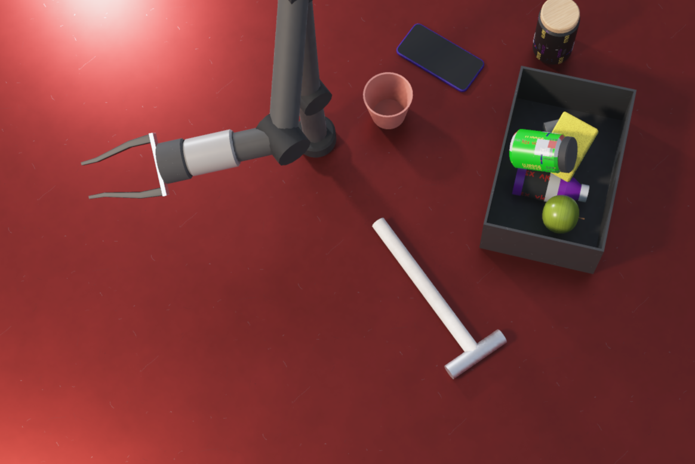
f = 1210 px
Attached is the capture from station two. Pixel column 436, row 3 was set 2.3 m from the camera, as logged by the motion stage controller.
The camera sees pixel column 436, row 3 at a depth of 2.3 m.
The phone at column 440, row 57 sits 2.25 m from the camera.
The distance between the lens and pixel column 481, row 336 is 2.08 m.
